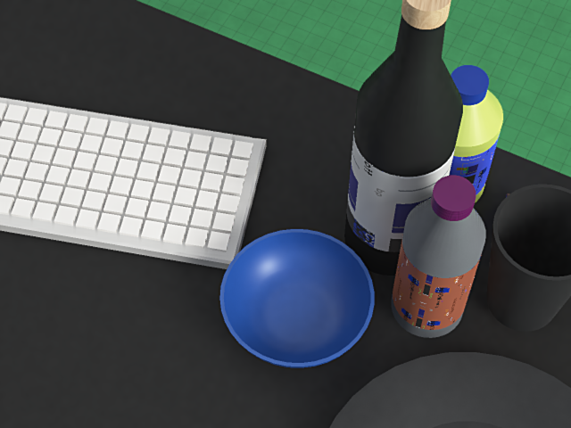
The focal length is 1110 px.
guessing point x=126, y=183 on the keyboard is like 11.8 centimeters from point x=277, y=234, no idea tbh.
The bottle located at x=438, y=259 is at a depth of 79.5 centimeters.
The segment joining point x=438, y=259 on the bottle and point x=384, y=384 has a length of 12.3 centimeters.
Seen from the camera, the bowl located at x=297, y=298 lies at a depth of 91.3 centimeters.
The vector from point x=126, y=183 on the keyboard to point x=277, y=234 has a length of 14.6 centimeters.
